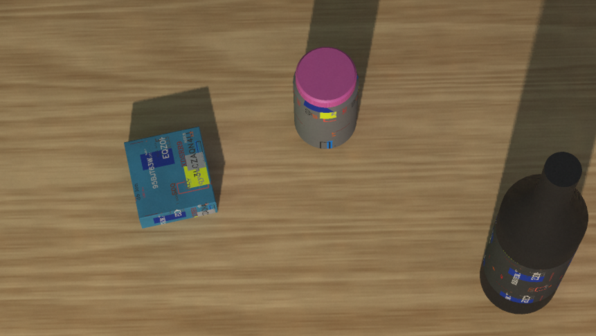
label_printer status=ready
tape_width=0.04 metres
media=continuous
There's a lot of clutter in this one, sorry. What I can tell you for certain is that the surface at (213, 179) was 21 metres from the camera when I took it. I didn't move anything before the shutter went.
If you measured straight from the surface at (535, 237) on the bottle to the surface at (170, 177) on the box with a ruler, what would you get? The distance is about 0.39 metres.
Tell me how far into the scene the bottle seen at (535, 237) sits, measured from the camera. Maybe 1.37 metres.
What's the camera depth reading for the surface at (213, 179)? Roughly 1.61 metres. The 21 metres figure must have the wrong number or unit.
